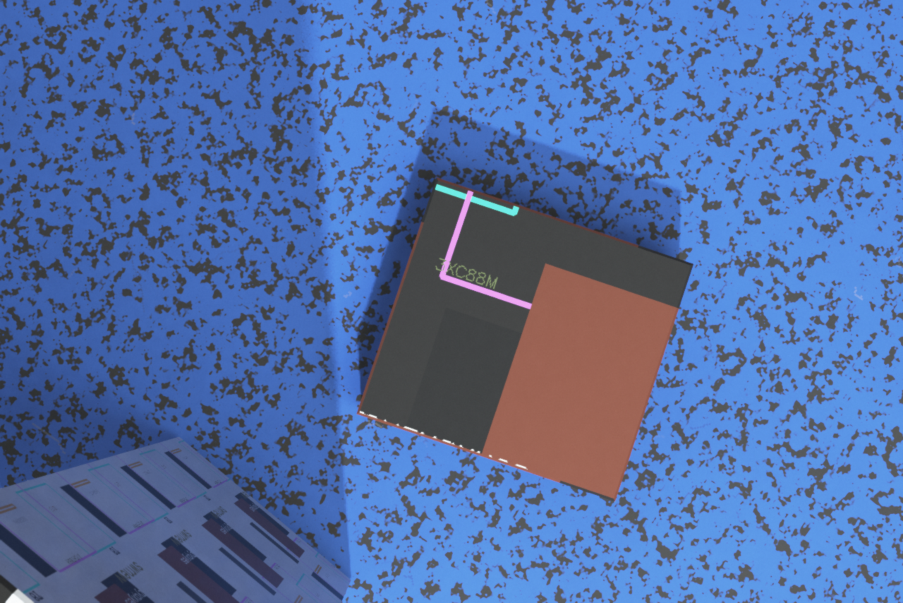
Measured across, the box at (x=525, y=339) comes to 0.08 metres.
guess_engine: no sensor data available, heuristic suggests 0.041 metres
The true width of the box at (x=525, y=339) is 0.08 metres.
